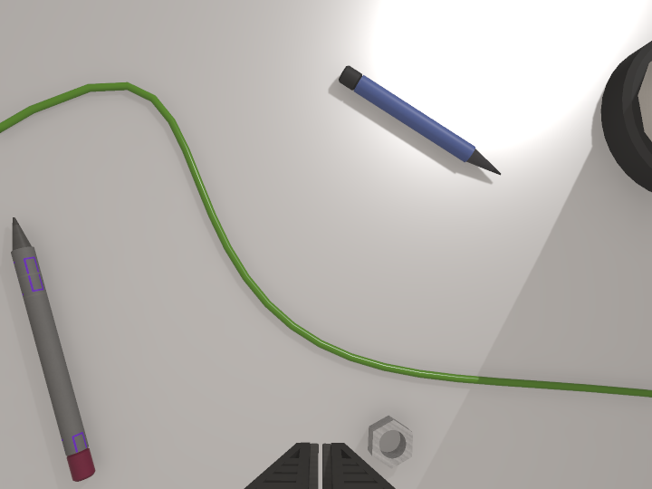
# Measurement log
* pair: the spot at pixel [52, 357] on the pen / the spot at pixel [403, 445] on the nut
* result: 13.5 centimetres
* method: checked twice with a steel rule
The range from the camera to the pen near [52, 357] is 18.6 centimetres.
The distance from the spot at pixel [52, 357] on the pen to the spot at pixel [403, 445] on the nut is 13.5 centimetres.
